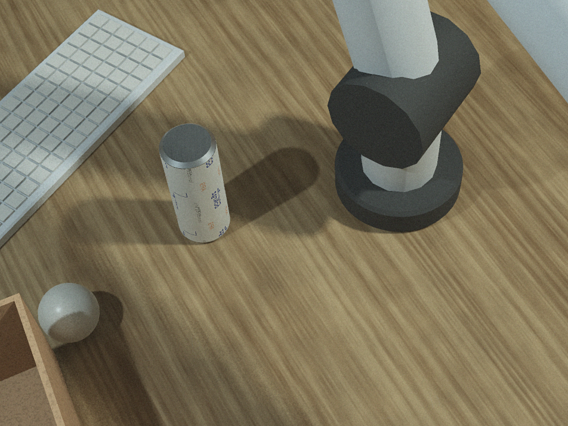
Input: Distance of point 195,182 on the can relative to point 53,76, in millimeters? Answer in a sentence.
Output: Taking depth into account, point 195,182 on the can and point 53,76 are 302 mm apart.
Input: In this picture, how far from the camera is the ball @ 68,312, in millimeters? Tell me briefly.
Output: The ball @ 68,312 sits 872 mm from the camera.
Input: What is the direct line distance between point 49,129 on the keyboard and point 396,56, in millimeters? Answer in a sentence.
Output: As the crow flies, point 49,129 on the keyboard to point 396,56 is 426 mm.
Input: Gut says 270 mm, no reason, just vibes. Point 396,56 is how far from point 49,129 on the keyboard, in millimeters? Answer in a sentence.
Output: A straight line from point 49,129 on the keyboard to point 396,56 would be 426 mm long.
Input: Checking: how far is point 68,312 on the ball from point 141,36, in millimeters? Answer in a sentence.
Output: A string stretched from point 68,312 on the ball to point 141,36 would measure 386 mm.
